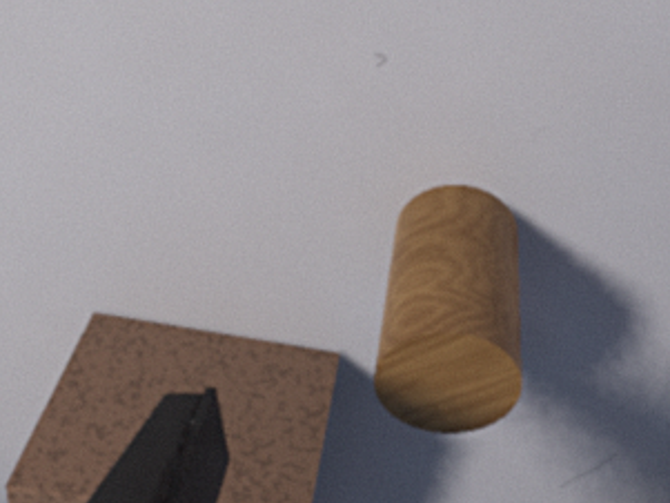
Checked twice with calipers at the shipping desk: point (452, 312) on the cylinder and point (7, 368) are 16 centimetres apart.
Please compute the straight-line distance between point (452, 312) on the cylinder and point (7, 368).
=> 16 centimetres
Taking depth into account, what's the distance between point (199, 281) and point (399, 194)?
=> Straight line: 6.5 centimetres.
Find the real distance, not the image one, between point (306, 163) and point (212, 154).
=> Straight line: 2.3 centimetres.
